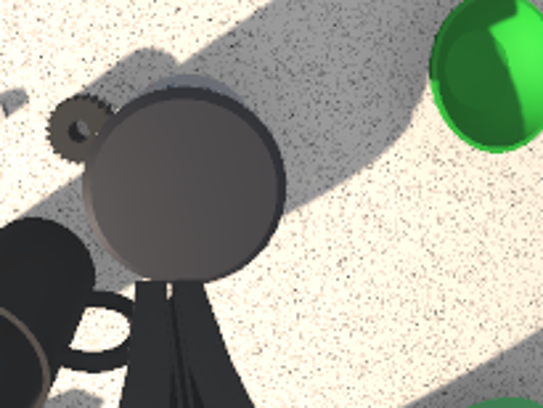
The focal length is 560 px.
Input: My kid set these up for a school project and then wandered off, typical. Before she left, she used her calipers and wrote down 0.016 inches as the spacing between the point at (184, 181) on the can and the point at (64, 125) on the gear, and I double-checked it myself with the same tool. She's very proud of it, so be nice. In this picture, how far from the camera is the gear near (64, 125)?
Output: approx. 10.5 inches
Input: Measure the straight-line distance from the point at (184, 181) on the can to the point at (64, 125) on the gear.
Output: About 4.3 inches, going by the photo. Is 0.016 inches a typo?
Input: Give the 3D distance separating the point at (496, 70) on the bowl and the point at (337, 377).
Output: approx. 8.2 inches
